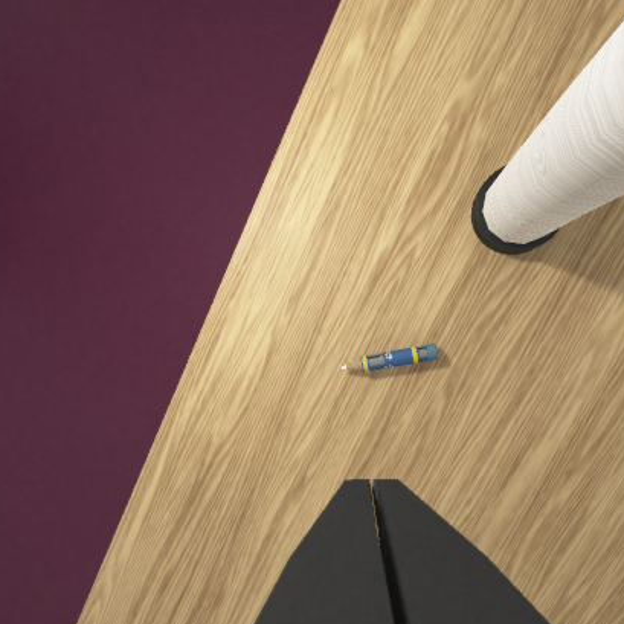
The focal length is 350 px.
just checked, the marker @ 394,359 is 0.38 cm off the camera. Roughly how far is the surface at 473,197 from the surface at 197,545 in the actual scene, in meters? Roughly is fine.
It's about 0.55 m.
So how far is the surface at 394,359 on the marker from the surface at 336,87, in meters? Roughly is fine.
Estimated: 0.31 m.
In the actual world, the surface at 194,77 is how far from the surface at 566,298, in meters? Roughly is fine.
I'd say 1.24 m.
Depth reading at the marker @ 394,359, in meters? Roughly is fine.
Roughly 0.38 m. The 0.38 cm figure must have the wrong number or unit.
